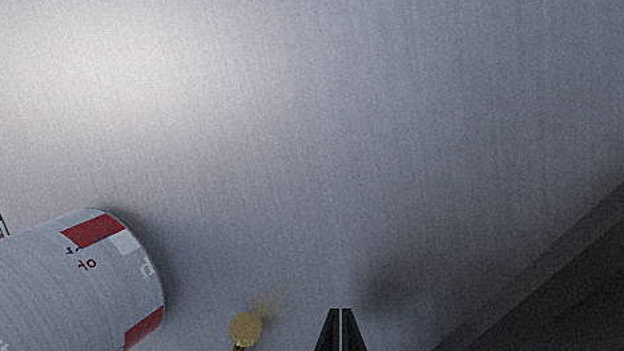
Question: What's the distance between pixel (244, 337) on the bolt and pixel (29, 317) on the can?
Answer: roughly 0.068m

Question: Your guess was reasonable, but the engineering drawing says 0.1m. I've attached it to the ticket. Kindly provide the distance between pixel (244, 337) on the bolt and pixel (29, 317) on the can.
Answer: The answer is 0.1m.

